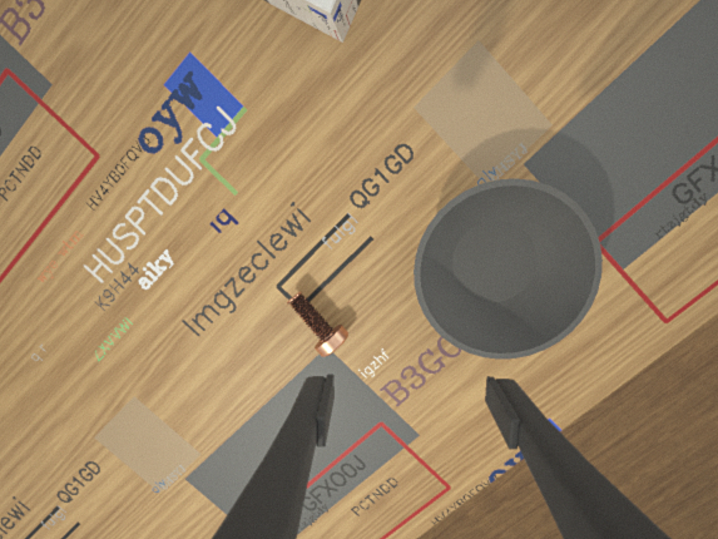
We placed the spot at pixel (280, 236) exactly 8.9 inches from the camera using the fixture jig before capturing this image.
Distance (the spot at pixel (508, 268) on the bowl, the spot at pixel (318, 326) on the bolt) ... 4 inches.
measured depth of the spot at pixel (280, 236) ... 8.9 inches.
